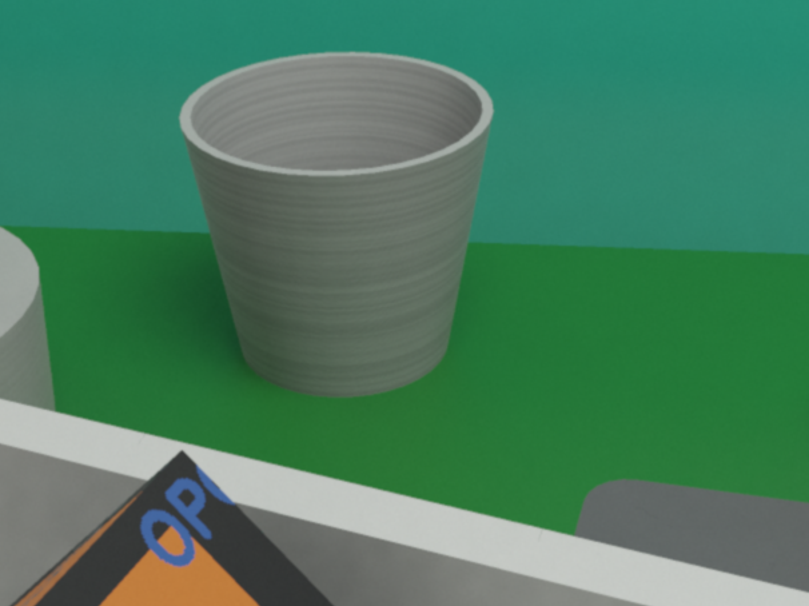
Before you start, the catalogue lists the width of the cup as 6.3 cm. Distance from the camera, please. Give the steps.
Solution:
Physical size = 6.3 cm, as given
Edge pixels: (208, 224), (470, 224)
Apparent size = 470 - 208 = 262 px
Focal length ≈ 1760 px
Depth = focal length · physical size / apparent size = 1760 · 6.3 / 262 = 42.3 cm
